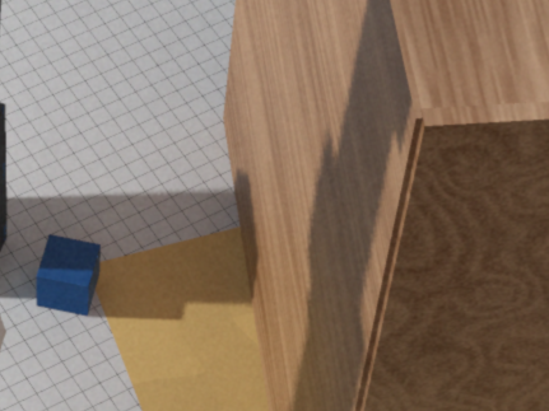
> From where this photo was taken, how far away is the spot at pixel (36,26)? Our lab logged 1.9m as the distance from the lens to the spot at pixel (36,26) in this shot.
The stated value is 1.9m.
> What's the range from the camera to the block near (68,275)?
1.71m.
